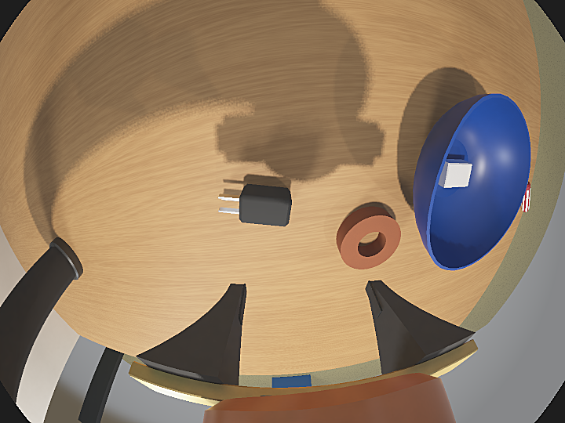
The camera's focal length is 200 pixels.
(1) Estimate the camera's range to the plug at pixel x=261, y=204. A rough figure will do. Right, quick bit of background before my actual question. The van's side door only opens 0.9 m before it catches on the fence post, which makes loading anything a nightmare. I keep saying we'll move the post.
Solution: Approximately 0.16 m
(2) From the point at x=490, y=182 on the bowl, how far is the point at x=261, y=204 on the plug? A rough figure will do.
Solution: Approximately 0.27 m
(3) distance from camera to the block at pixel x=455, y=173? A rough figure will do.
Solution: Approximately 0.15 m
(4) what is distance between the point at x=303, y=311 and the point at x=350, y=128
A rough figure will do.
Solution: Approximately 0.24 m
